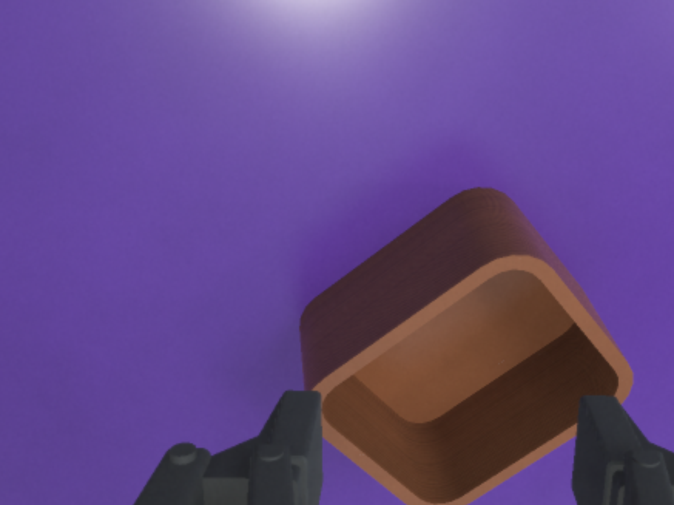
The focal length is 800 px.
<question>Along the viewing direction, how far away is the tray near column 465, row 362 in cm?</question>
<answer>29.9</answer>
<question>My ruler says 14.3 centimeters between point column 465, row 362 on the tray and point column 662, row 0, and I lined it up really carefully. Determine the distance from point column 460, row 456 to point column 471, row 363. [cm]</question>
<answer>3.4</answer>
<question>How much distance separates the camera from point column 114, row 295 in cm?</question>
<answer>27.4</answer>
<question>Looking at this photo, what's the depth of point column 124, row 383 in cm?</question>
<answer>29.4</answer>
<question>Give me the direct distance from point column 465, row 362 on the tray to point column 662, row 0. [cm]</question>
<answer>14.3</answer>
